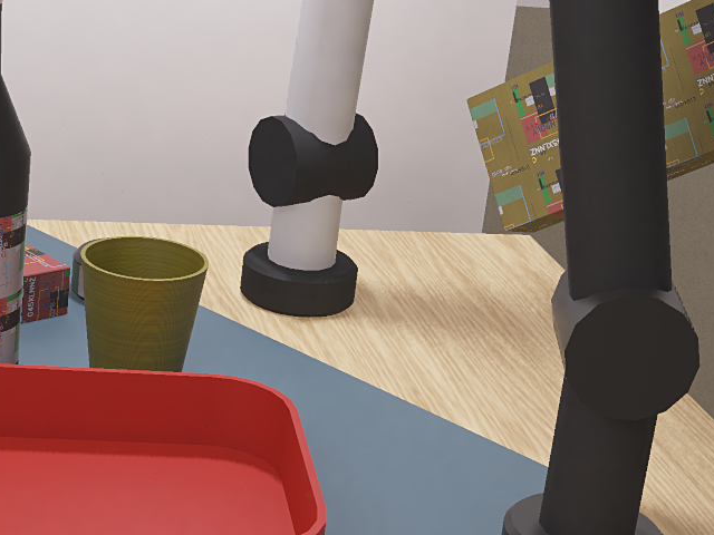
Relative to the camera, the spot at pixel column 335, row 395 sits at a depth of 131.8 centimetres.
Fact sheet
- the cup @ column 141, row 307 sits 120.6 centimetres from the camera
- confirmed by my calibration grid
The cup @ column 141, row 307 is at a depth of 120.6 centimetres.
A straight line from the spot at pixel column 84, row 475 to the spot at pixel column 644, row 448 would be 34.9 centimetres long.
